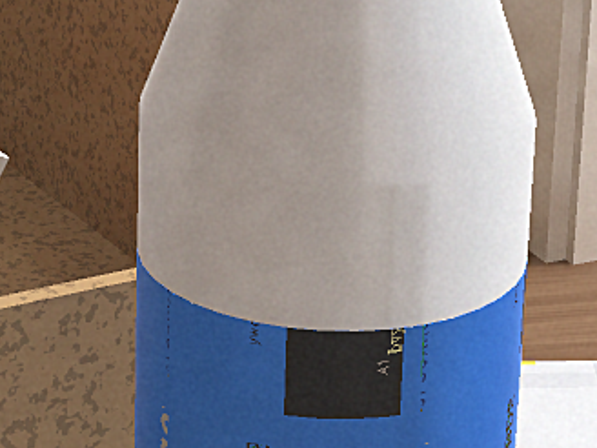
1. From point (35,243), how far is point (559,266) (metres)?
I get 0.127 metres.
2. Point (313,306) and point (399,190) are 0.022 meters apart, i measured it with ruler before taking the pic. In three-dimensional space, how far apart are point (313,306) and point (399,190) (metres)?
The answer is 0.022 metres.
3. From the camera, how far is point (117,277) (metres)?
That's 0.579 metres.
